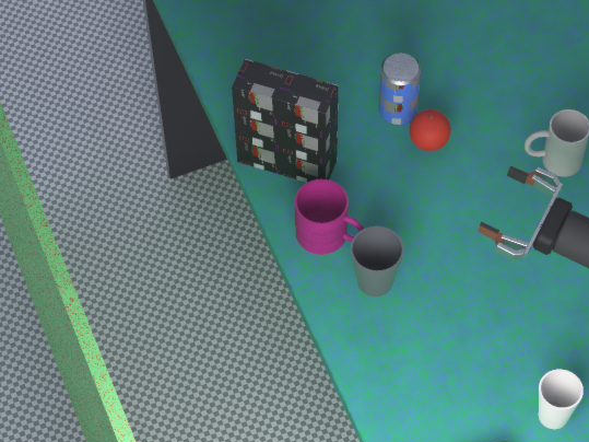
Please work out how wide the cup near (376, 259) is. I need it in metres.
0.07
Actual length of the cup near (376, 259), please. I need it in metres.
0.11
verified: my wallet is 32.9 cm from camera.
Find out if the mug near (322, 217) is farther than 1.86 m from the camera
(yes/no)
yes
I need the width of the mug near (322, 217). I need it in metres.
0.1
